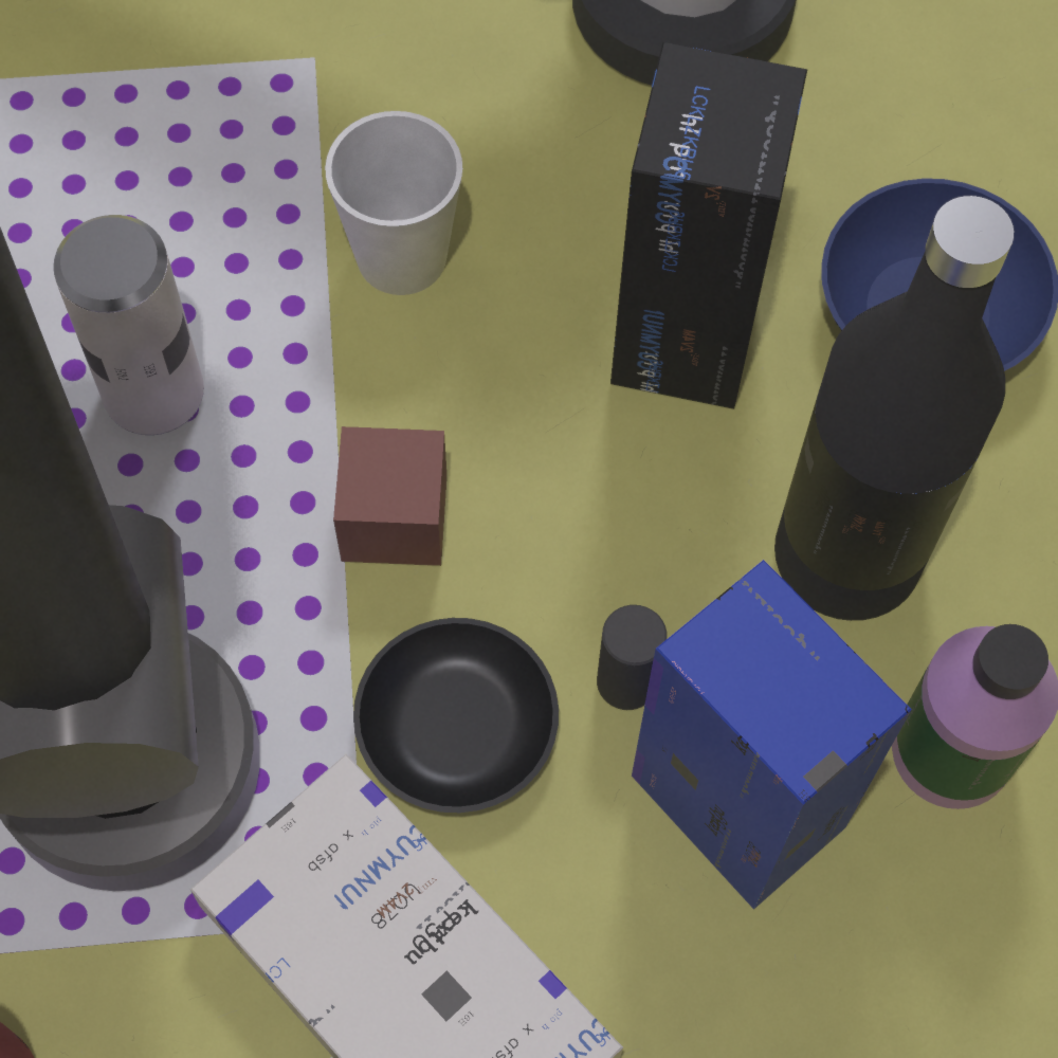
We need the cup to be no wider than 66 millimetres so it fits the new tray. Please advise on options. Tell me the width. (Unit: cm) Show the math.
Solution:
Depth ≈ 102.8 cm
Opposite edges: (342, 223), (461, 178)
Size in pixels = √((461 - 342)² + (223 - 178)²) = 127 px
Focal length ≈ 2020 px
Actual size = depth × size in pixels / focal length = 102.8 × 127 / 2020 = 6.5 cm
